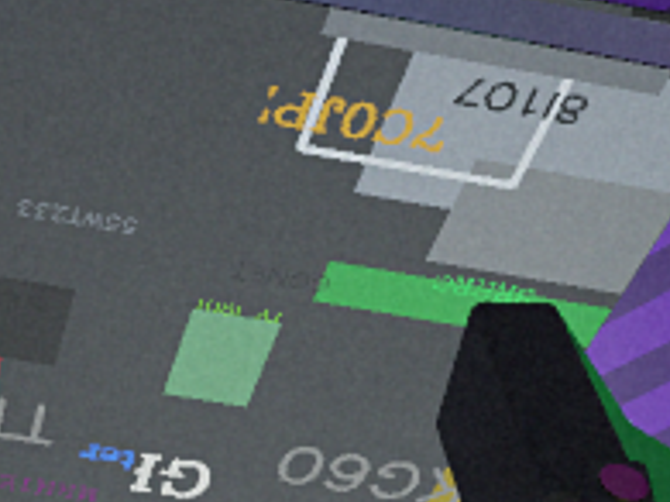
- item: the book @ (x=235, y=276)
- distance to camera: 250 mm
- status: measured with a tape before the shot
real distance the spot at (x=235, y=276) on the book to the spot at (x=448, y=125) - 52 mm
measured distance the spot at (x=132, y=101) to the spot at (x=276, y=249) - 46 mm
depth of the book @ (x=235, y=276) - 250 mm
